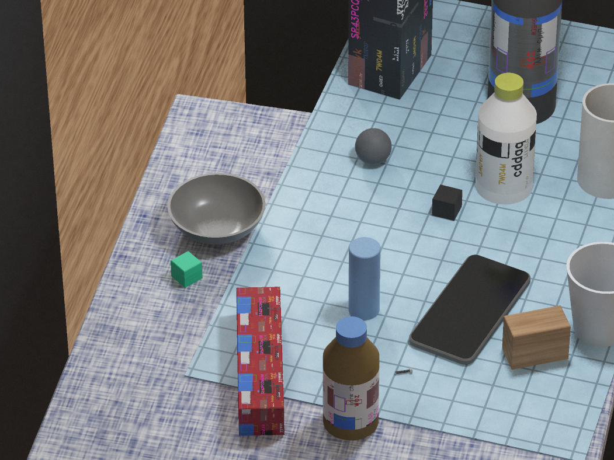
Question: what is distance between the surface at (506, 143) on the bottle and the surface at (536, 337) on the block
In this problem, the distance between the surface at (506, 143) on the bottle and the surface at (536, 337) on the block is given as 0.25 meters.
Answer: 0.25 meters

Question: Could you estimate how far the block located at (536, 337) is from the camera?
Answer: 3.04 meters

